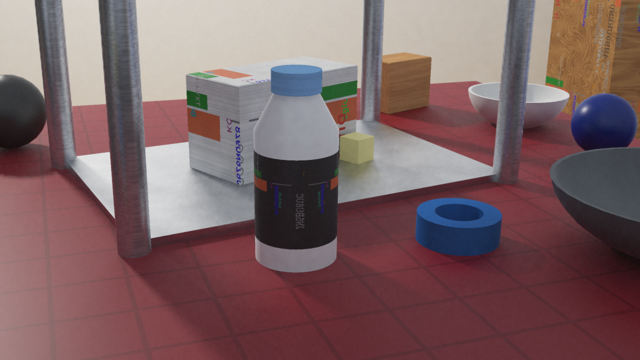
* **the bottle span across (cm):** 5
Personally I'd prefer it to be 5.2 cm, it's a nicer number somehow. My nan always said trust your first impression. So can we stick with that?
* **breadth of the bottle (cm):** 5
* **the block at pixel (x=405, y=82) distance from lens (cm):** 84.9
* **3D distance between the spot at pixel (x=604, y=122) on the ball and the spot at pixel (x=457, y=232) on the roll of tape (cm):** 26.1
